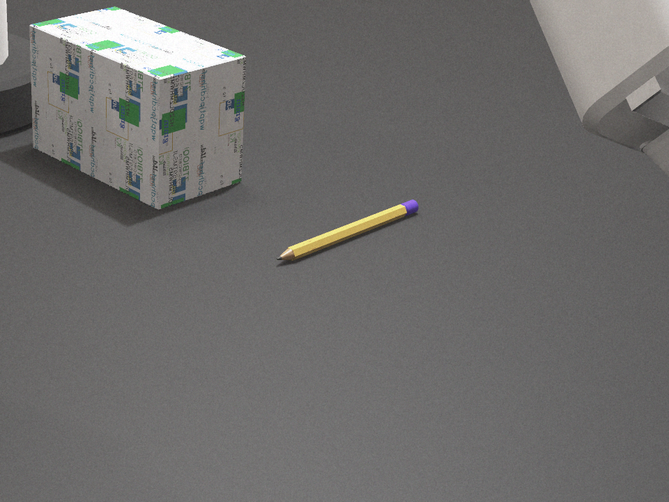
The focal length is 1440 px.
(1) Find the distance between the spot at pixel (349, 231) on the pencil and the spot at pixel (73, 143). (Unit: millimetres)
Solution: Around 182 mm
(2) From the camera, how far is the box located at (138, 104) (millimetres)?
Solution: Around 800 mm
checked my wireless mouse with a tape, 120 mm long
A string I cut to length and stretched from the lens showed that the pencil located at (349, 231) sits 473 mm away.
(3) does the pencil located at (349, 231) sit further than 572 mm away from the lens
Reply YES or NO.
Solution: NO
